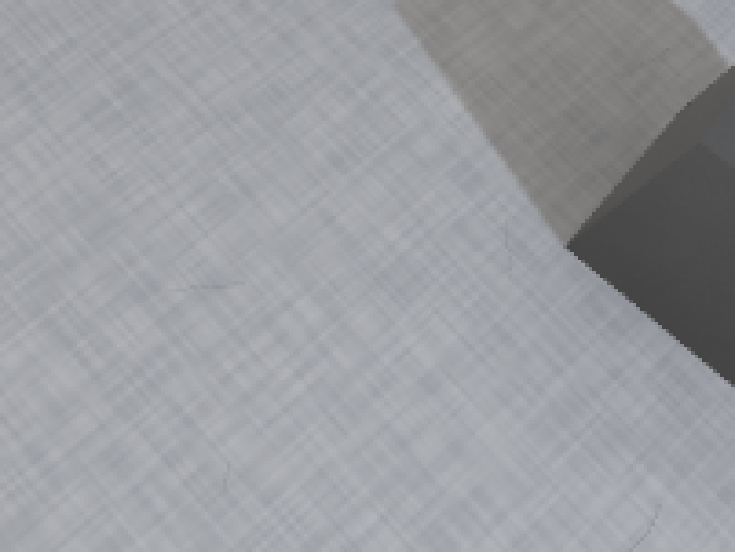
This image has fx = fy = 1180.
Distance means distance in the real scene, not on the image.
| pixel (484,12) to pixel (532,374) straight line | 83 mm |
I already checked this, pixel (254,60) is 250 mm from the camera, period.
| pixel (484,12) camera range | 273 mm |
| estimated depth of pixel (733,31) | 292 mm |
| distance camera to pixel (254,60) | 250 mm |
